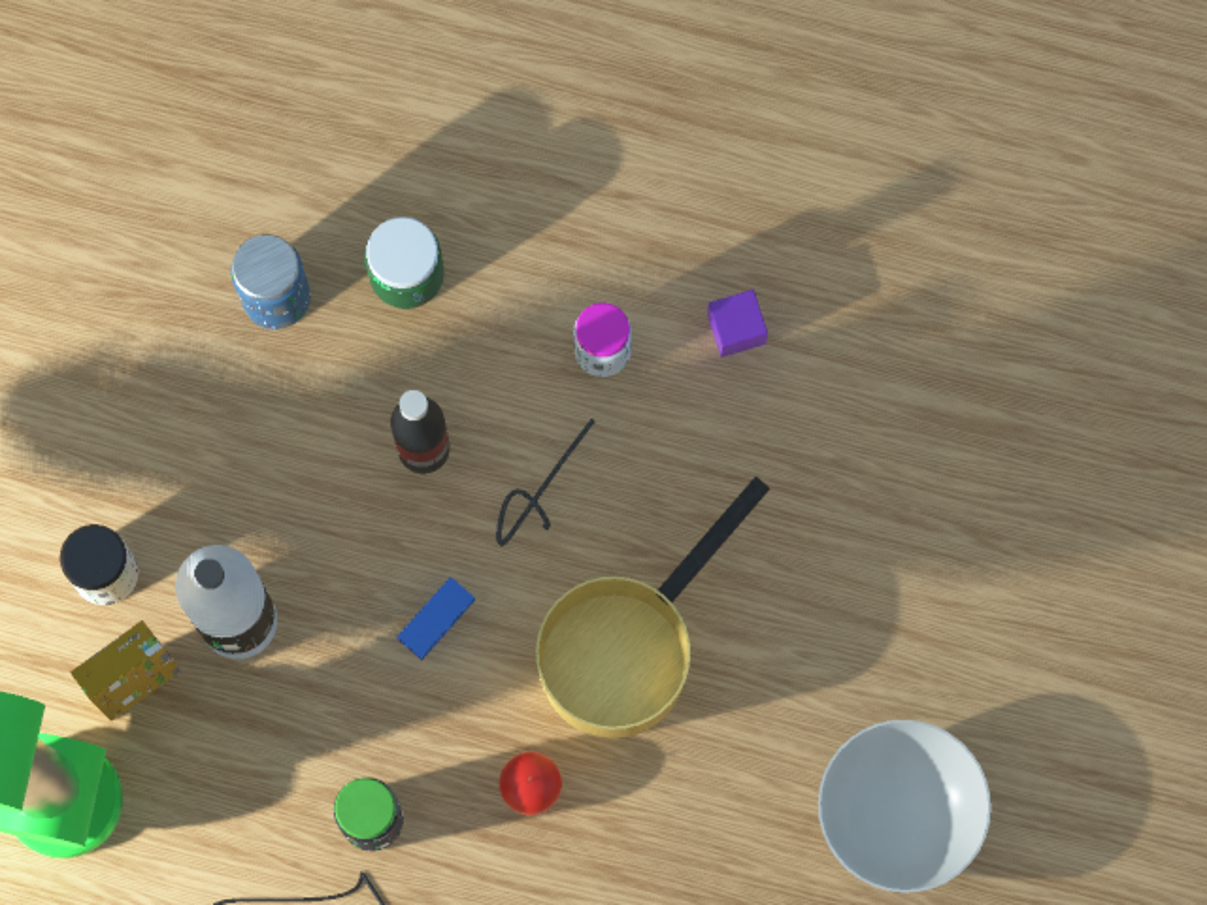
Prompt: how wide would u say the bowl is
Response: 0.19 meters

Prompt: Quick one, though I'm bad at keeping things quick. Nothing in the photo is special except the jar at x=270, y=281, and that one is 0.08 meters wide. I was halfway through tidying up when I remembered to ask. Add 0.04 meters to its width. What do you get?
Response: 0.12 meters

